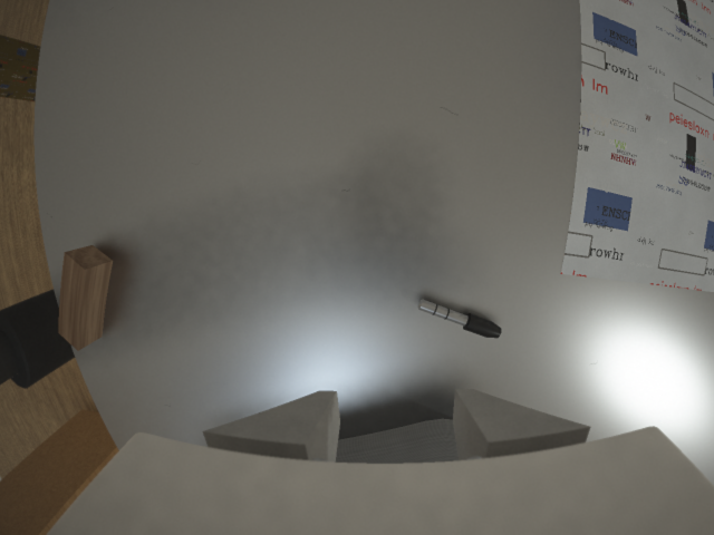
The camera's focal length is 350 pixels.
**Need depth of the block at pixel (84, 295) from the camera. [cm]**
19.3 centimeters

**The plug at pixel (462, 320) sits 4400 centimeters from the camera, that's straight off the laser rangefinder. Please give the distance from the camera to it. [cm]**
I think there's been a mix-up: it looks like 18.6 centimeters, not 4400 centimeters.

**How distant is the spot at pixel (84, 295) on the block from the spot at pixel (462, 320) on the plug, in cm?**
25.3 centimeters

